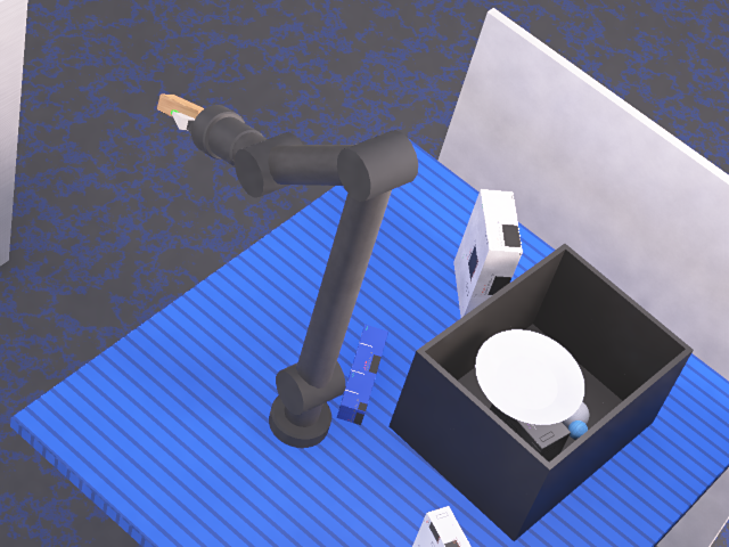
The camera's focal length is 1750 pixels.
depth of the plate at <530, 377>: 3 m.
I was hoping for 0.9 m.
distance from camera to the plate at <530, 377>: 3 m.
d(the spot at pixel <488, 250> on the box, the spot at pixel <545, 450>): 0.4 m.
